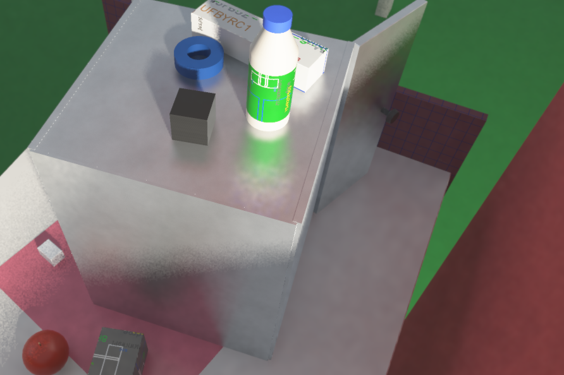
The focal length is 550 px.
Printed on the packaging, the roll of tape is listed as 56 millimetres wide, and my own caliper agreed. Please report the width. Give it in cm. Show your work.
Real span = 5.6 cm (your figure)
Answer: 5.6 cm
